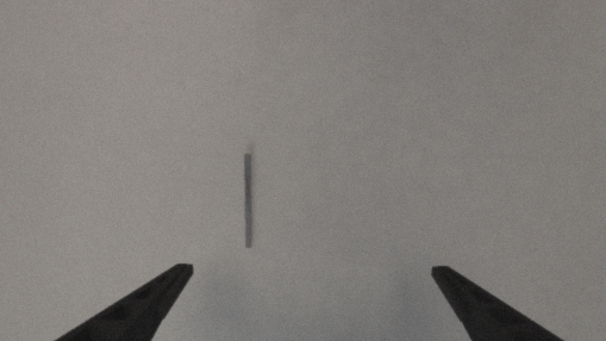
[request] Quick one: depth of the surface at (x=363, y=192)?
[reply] Approx. 0.181m.
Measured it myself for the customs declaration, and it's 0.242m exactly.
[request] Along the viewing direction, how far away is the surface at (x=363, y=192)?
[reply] 0.242m.
